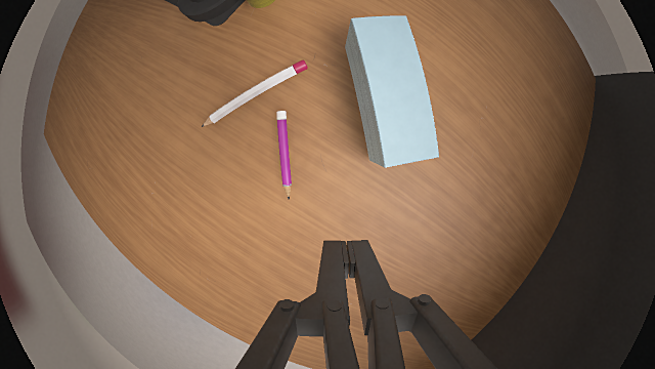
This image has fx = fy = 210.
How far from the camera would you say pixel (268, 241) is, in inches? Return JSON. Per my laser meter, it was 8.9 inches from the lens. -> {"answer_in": 8.9}
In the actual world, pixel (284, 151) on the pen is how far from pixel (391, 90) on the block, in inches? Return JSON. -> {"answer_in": 4.3}
